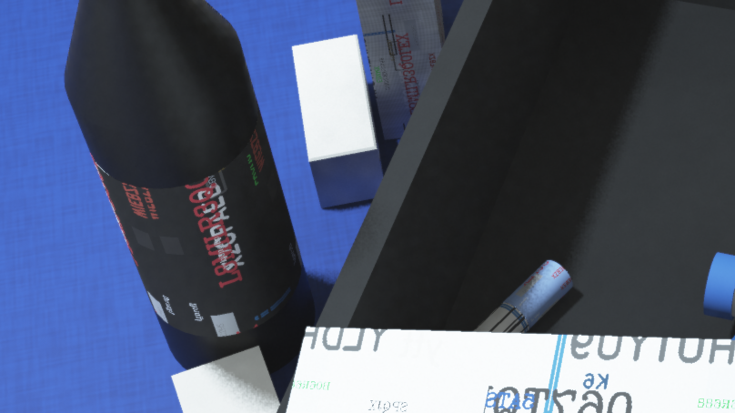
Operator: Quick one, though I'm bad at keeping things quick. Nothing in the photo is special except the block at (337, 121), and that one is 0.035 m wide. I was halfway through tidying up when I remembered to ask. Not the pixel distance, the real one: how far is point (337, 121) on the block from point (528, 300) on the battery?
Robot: It comes to 0.142 m.
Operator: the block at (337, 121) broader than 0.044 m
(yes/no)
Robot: No
